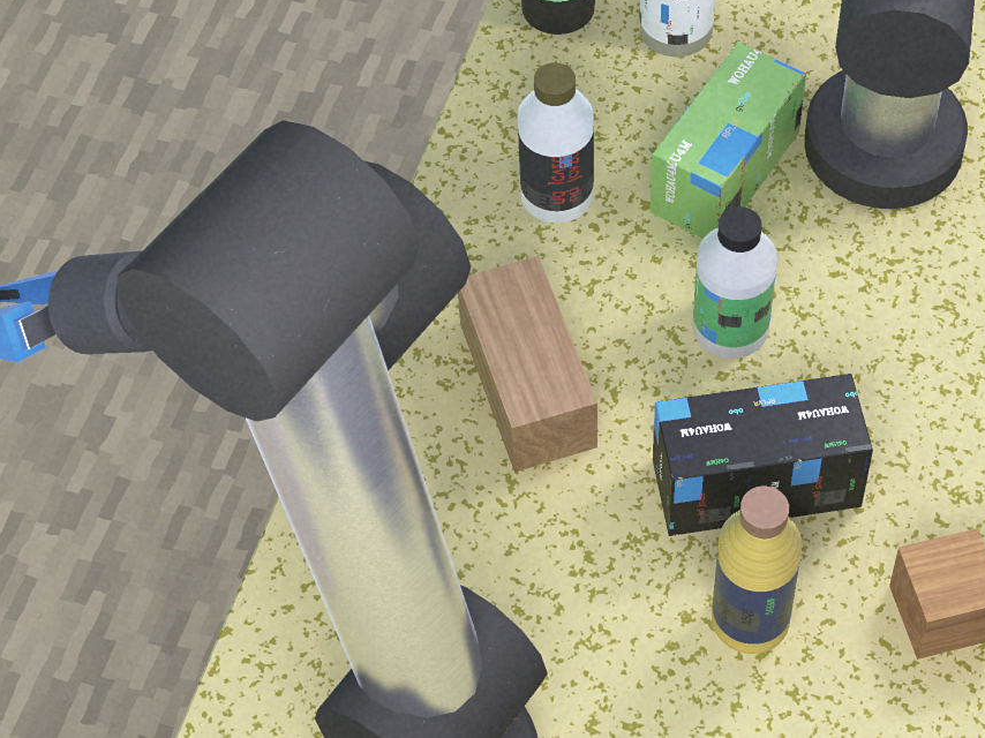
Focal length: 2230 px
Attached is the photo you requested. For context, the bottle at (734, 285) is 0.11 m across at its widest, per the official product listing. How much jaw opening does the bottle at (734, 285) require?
0.11 m
